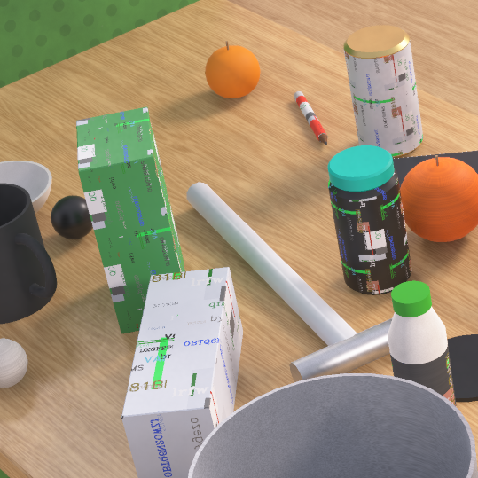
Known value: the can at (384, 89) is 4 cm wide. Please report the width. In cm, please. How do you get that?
True span ~ 4.0 cm (given)
No estimate is needed, so the answer is 4.0 cm.
